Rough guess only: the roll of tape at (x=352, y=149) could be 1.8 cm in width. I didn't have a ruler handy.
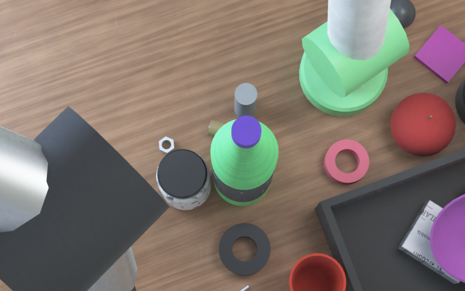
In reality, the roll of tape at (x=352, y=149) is 5.8 cm wide.
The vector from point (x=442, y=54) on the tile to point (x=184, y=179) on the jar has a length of 39.9 cm.
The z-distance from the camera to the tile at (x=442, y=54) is 120.5 cm.
